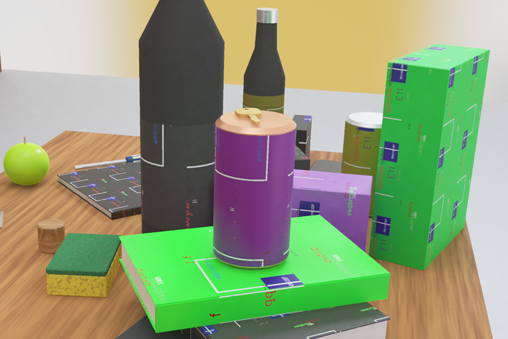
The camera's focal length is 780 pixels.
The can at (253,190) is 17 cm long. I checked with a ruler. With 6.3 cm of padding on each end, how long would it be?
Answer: That comes to 29.6 cm.
